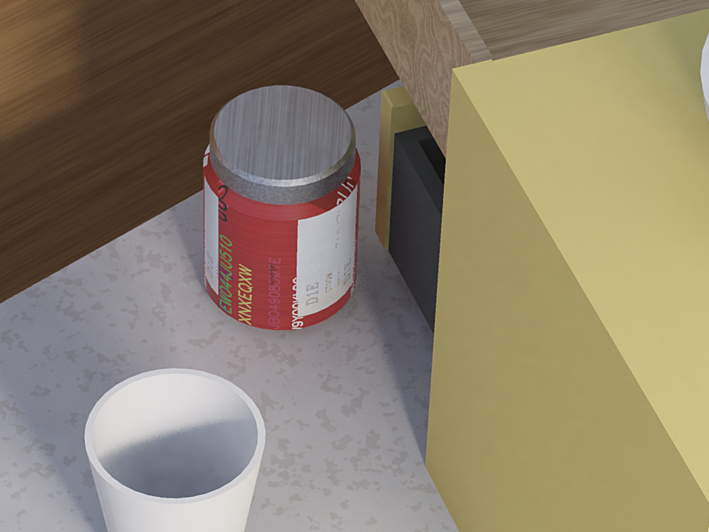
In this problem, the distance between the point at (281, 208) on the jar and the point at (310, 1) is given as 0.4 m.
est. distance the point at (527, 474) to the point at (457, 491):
0.1 m.
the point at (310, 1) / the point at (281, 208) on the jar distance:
0.4 m.
